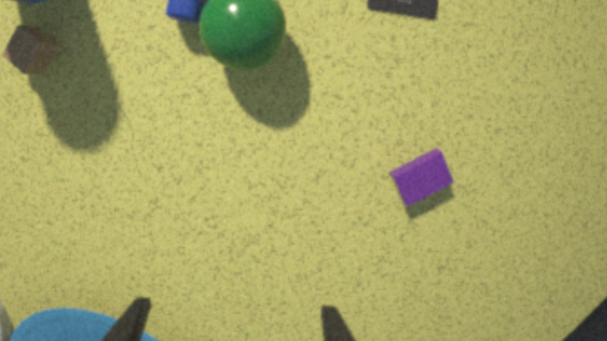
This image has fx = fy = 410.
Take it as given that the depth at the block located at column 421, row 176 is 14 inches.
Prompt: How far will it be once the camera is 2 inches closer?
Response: 12 inches

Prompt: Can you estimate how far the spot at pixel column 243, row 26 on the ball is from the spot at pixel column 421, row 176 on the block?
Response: 7.8 inches

